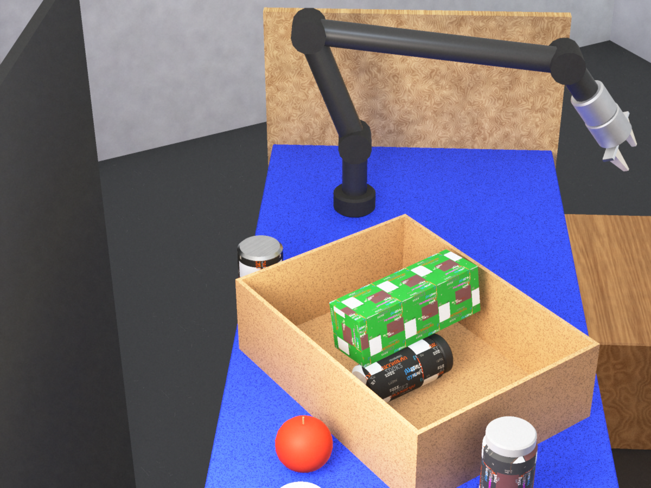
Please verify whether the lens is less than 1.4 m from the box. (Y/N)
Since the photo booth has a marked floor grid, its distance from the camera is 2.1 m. N.
